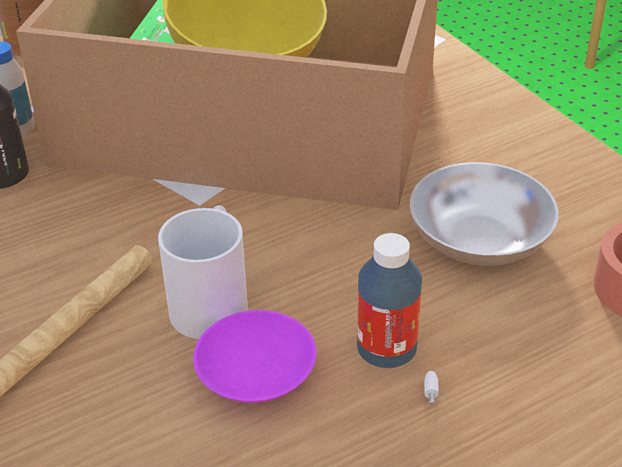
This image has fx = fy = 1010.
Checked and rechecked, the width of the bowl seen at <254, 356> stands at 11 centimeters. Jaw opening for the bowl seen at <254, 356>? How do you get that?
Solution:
True size = 11.0 cm (your figure)
So the width is 11.0 cm.
